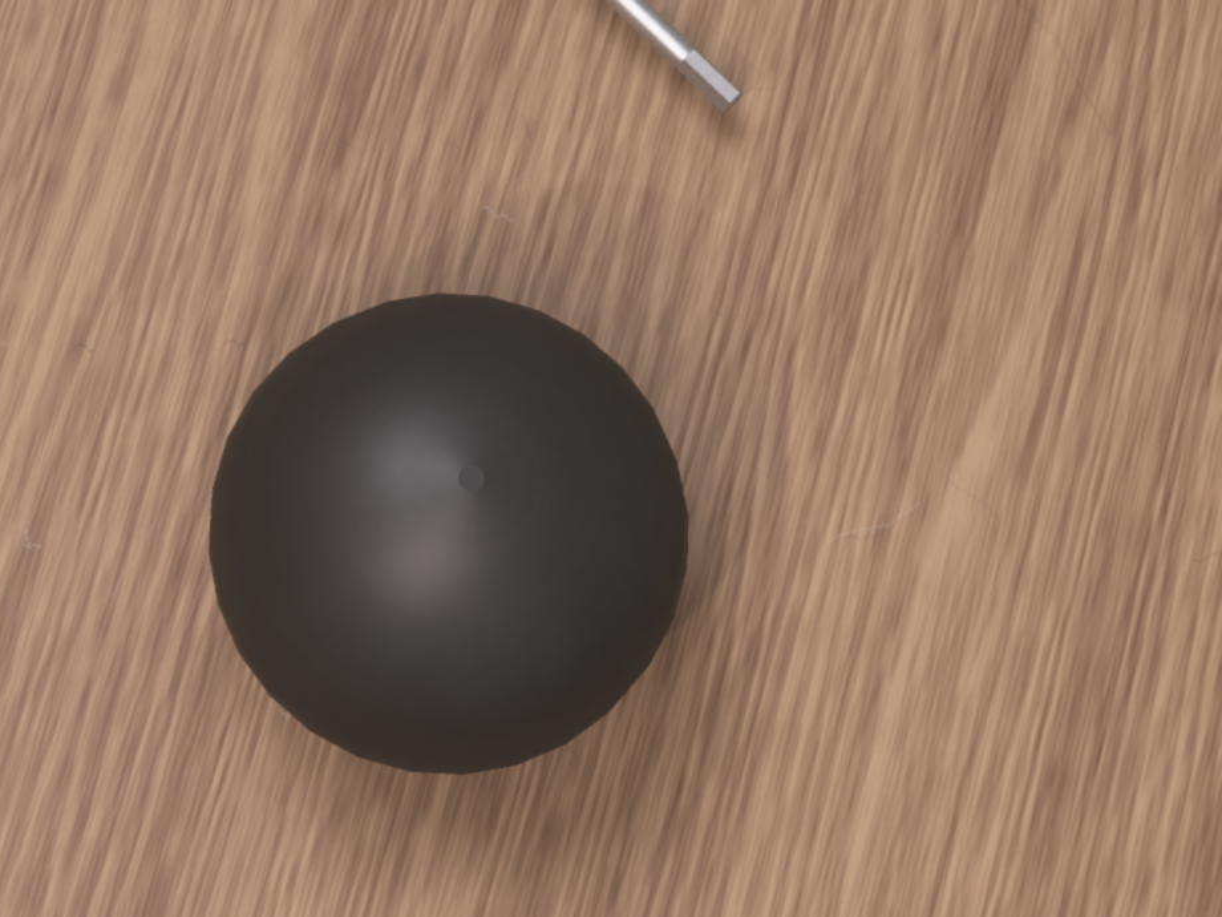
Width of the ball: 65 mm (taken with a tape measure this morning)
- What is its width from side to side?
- 65 mm.
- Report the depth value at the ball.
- 439 mm.
